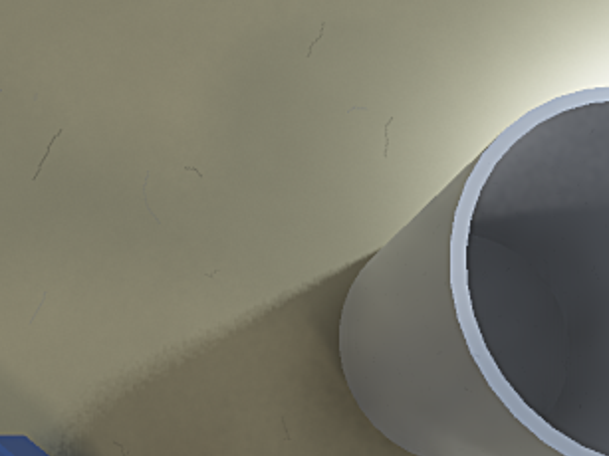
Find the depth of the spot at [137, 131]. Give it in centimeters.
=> 24.5 cm
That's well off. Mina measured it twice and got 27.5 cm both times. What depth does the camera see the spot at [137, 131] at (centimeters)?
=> 27.5 cm
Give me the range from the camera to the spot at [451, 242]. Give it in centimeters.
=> 15.8 cm
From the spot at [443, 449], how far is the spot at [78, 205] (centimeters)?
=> 14.6 cm
